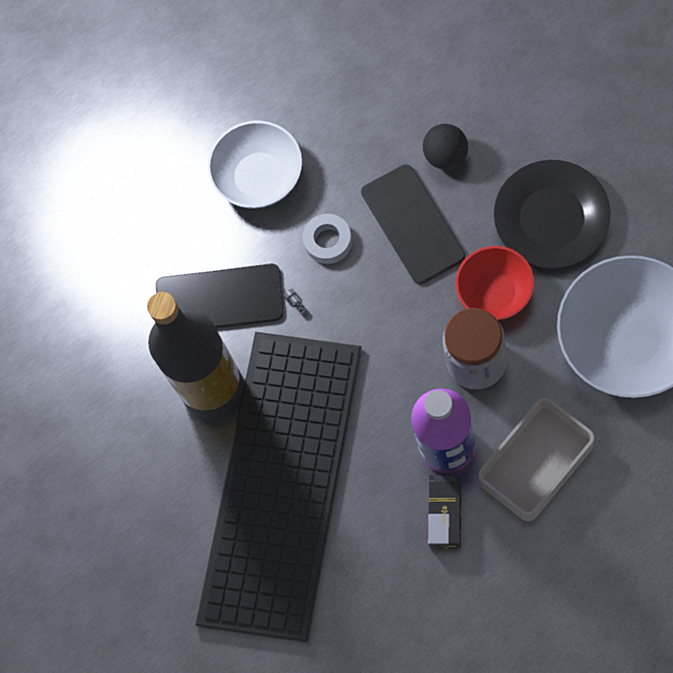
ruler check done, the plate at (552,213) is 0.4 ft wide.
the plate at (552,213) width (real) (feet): 0.4
